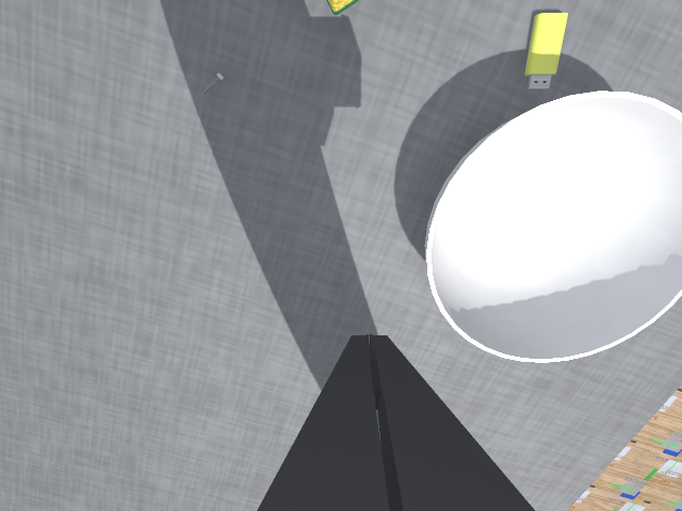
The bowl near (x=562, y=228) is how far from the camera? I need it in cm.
About 26.5 cm from the camera.
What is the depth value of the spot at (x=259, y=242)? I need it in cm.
About 28.1 cm.
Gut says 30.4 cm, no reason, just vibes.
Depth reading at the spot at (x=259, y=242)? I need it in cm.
Somewhere near 28.1 cm.
